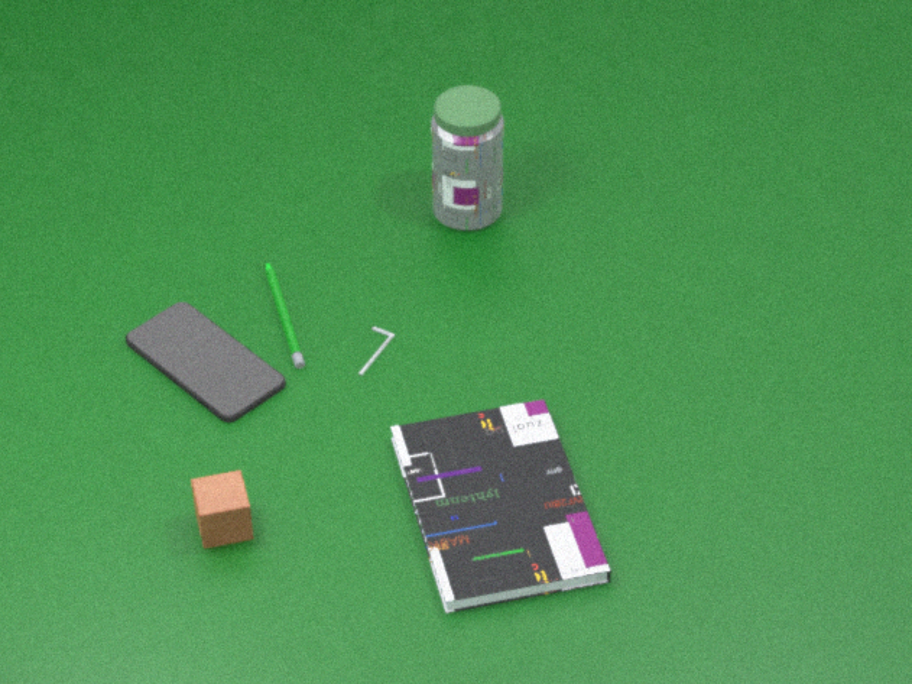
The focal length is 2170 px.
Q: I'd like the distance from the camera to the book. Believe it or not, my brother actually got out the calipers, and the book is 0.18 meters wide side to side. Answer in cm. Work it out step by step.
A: Physical span ≈ 18.0 cm (as stated)
Edge pixels: (421, 529), (575, 481)
Apparent span = sqrt((575 - 421)^2 + (529 - 481)^2) = 161 px
Depth = focal length * physical span / apparent span = 2170 * 18.0 / 161 = 242.6 cm
